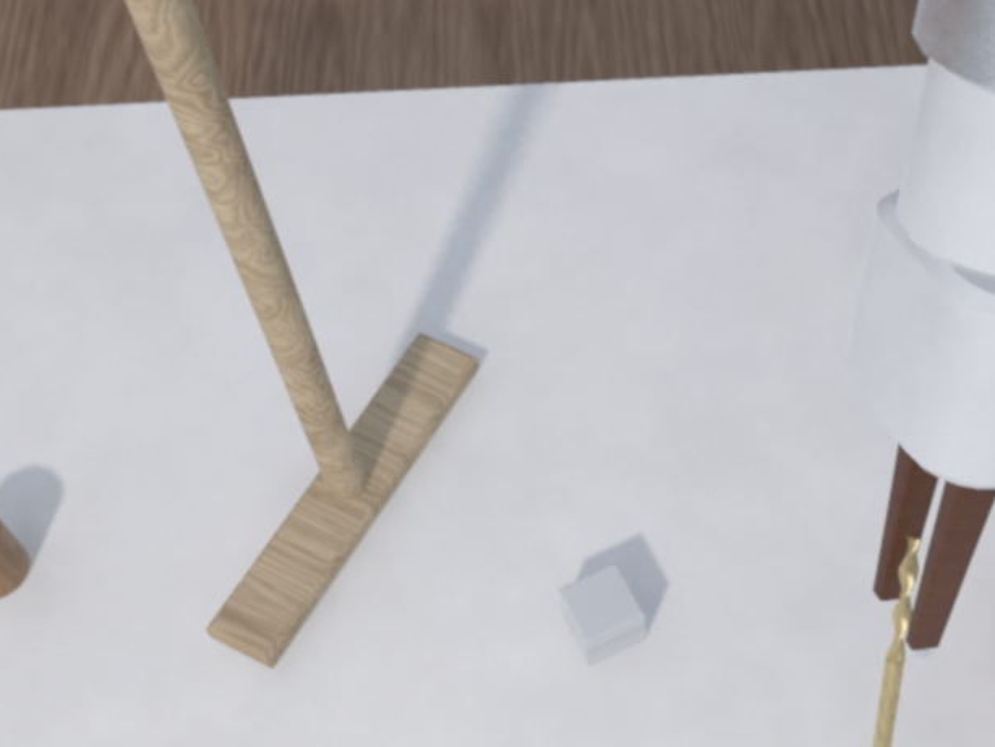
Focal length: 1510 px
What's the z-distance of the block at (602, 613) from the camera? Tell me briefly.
Its depth is about 59.1 cm.
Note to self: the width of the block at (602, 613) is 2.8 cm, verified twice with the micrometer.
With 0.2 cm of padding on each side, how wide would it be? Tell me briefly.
Going by the figure you gave, it's 3.2 cm.
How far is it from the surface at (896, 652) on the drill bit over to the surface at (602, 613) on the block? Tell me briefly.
Straight line: 13.1 cm.
